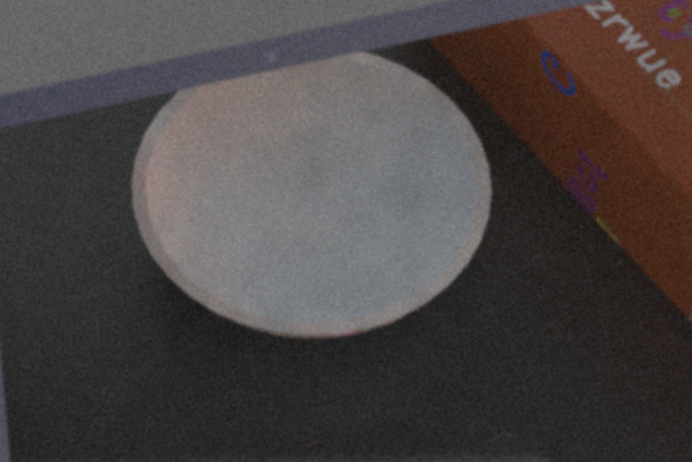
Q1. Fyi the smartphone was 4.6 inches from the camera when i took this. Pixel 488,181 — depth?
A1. about 33.8 inches

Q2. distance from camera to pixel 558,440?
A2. about 33.3 inches

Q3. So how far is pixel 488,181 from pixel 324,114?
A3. about 1.8 inches

